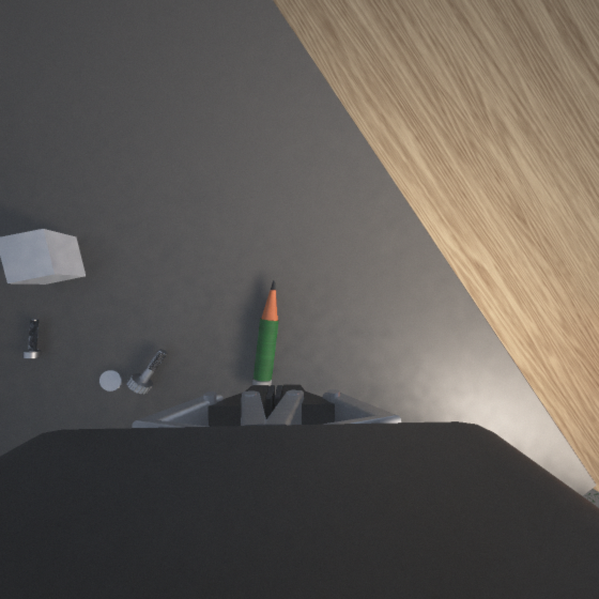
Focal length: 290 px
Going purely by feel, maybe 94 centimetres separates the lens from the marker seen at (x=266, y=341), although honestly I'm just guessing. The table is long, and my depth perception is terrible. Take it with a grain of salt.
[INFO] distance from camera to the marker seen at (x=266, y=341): 24.5 centimetres
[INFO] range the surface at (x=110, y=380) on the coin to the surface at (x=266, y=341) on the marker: 14.3 centimetres
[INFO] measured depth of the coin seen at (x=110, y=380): 25.3 centimetres
